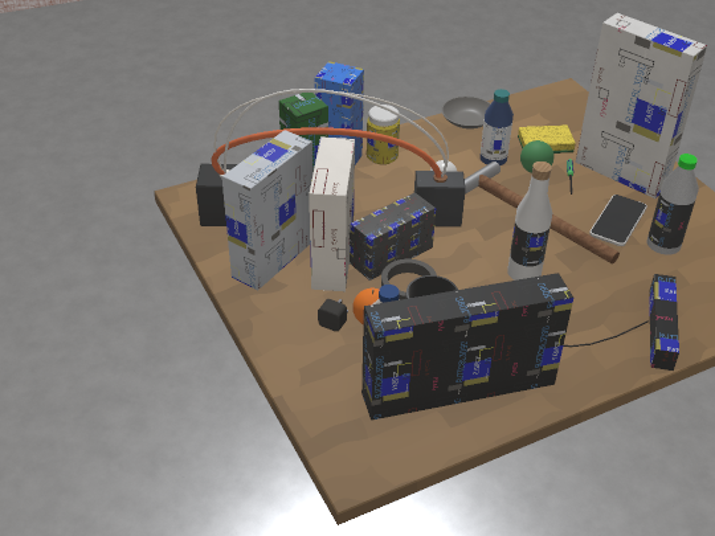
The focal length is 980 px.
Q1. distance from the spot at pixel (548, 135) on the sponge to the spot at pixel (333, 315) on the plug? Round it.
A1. 2 feet.

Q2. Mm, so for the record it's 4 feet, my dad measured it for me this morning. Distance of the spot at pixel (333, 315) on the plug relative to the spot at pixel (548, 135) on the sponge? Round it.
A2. 4 feet.

